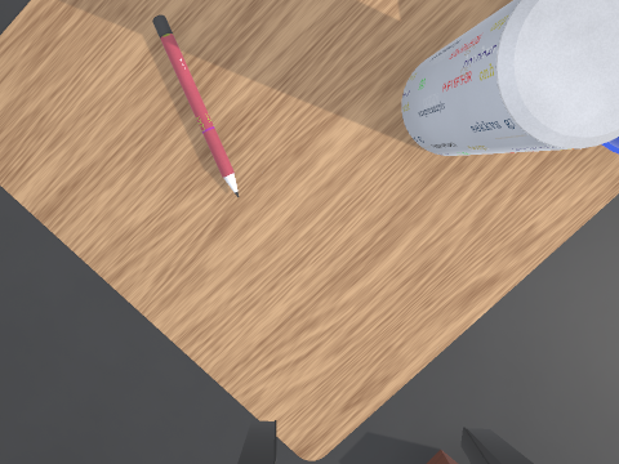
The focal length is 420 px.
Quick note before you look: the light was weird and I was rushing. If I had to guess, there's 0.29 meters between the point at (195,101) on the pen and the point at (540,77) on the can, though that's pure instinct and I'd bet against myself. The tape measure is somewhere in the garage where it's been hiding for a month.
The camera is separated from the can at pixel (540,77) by 0.162 meters.
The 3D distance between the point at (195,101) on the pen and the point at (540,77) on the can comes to 0.185 meters.
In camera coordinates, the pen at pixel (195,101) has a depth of 0.258 meters.
